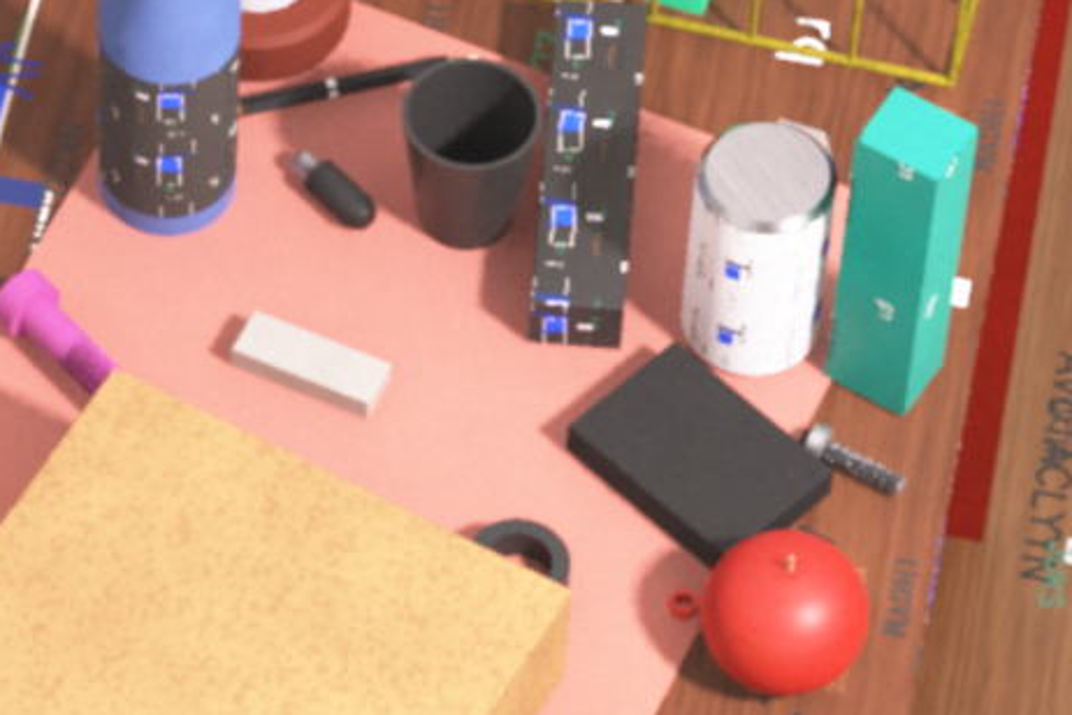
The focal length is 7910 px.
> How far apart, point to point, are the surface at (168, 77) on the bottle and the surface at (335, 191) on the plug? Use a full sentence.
The direct distance between the surface at (168, 77) on the bottle and the surface at (335, 191) on the plug works out to 0.14 m.
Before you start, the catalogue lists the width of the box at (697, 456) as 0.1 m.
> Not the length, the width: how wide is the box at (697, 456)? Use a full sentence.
Measured across, the box at (697, 456) comes to 0.1 m.
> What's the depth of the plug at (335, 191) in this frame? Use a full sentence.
Along the camera's viewing axis, the plug at (335, 191) is 3.57 m out.
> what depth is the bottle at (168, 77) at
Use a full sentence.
The bottle at (168, 77) has a depth from the camera of 3.49 m.
